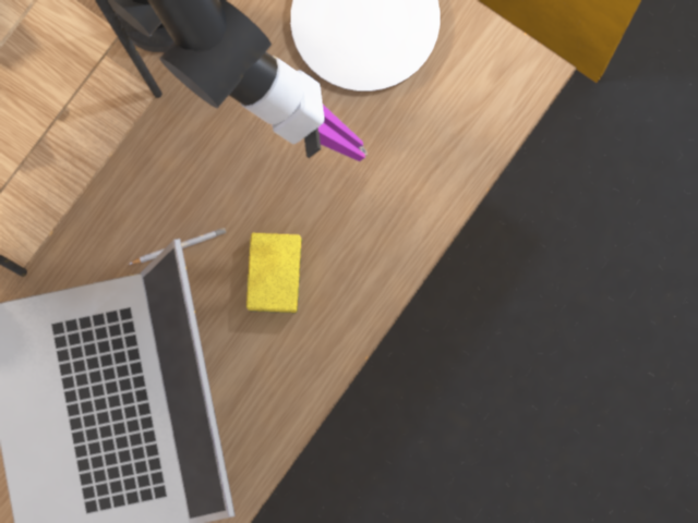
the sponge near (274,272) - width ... 0.07m
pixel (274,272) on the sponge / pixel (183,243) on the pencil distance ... 0.14m
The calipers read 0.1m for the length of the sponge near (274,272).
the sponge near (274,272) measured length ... 0.1m
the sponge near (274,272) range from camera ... 2.08m
